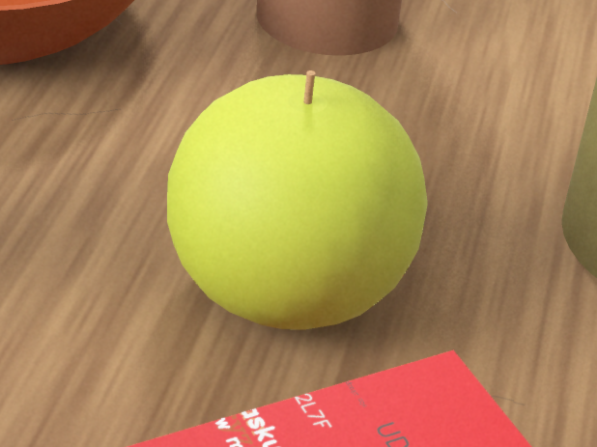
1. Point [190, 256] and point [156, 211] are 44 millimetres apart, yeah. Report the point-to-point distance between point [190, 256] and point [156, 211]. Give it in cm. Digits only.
4.4
